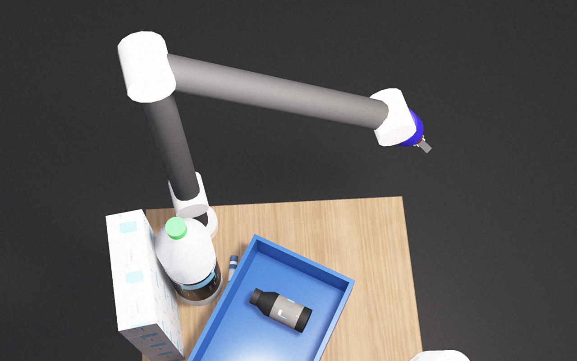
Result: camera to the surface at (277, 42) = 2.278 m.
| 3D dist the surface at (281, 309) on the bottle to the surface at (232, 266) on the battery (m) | 0.133 |
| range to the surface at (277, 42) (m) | 2.278 |
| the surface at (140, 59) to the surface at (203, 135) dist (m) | 1.339 |
